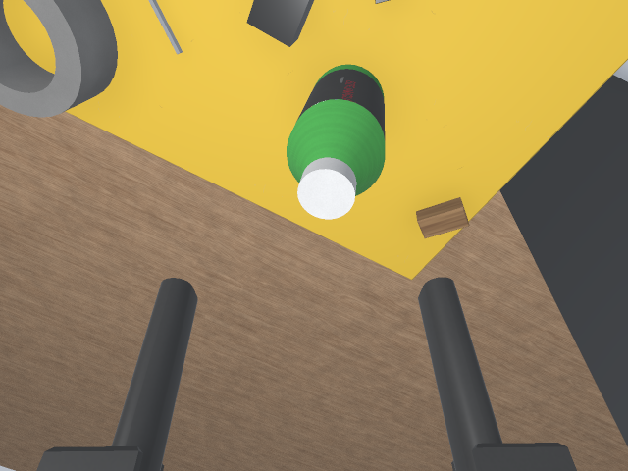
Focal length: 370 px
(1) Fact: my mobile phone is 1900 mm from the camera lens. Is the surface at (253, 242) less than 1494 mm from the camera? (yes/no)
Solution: yes
